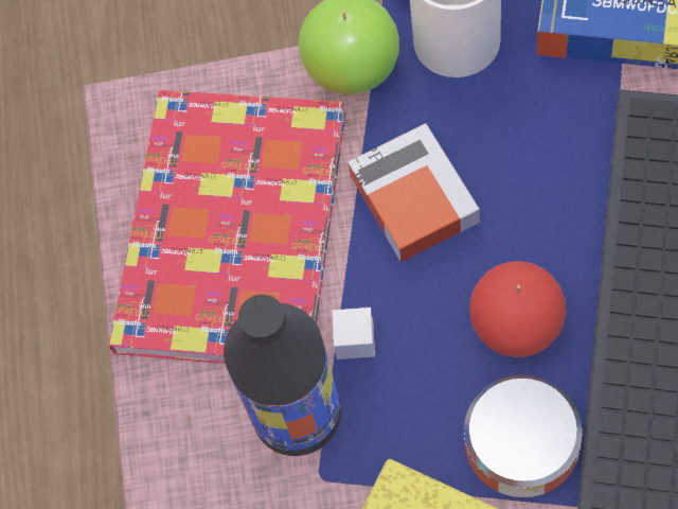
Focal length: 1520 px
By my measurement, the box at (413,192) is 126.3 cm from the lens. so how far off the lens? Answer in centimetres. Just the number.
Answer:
126.3
